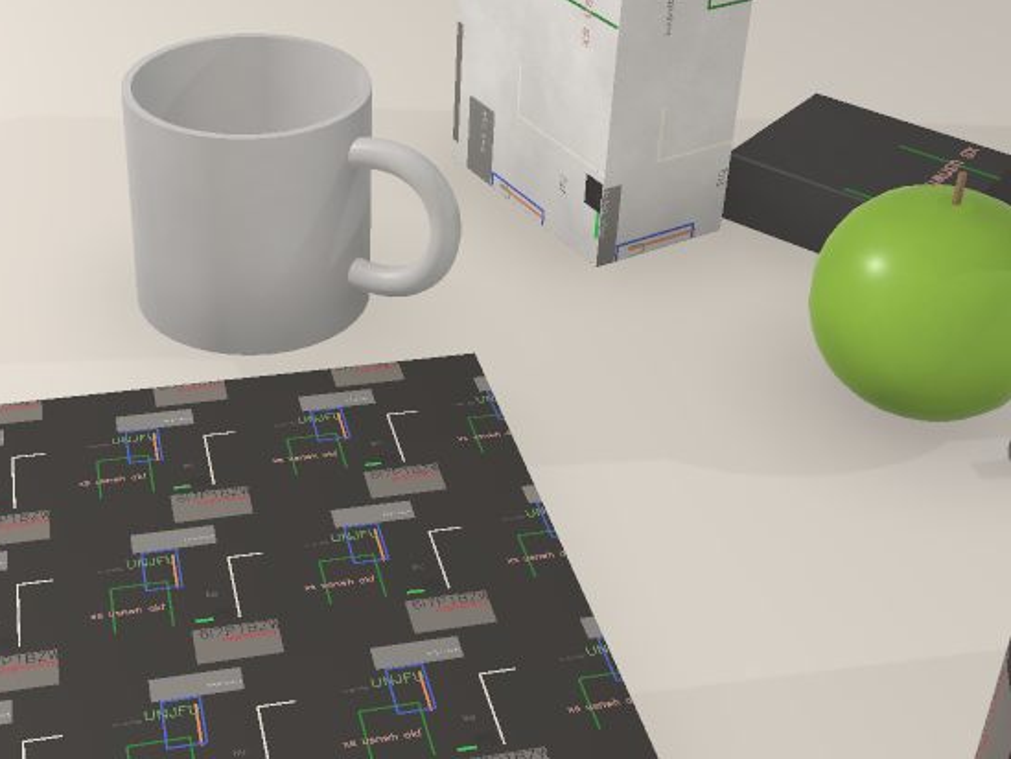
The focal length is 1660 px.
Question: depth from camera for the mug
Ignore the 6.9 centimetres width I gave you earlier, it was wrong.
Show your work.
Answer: Actual size: about 10.1 cm
Edge pixels: (131, 203), (443, 178)
Size in pixels = sqrt((443 - 131)^2 + (203 - 178)^2) = 313 px
Distance = focal length * actual size / size in pixels = 1660 * 10.1 / 313 = 53.6 cm
